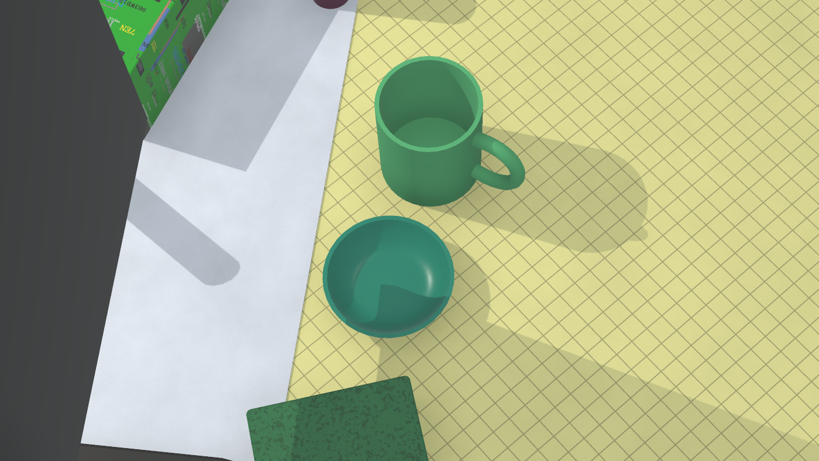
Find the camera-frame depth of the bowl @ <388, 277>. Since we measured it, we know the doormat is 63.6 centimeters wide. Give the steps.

Physical size ≈ 8.6 cm
Edge pixels: (330, 305), (446, 247)
Size in pixels = √((446 - 330)² + (305 - 247)²) = 130 px
Focal length ≈ 1470 px
Distance = focal length × physical size / size in pixels = 1470 × 8.6 / 130 = 97.2 cm
